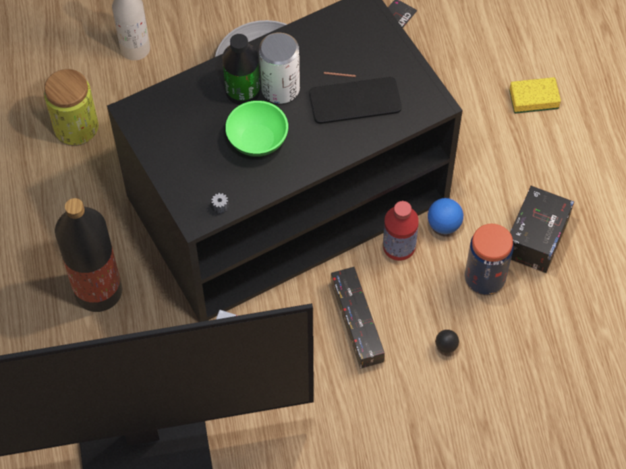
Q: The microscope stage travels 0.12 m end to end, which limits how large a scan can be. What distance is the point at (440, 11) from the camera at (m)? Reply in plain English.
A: The camera sees the point at (440, 11) at a depth of 3.06 m.
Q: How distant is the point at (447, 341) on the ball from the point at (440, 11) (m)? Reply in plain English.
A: The 3D distance between the point at (447, 341) on the ball and the point at (440, 11) comes to 0.76 m.
